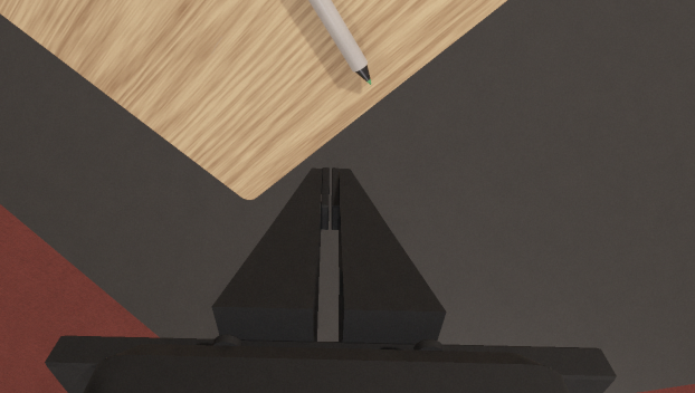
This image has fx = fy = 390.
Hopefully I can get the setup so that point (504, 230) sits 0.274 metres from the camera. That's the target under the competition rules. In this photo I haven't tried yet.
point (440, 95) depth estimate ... 0.281 metres
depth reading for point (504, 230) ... 0.366 metres
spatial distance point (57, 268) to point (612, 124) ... 2.061 metres
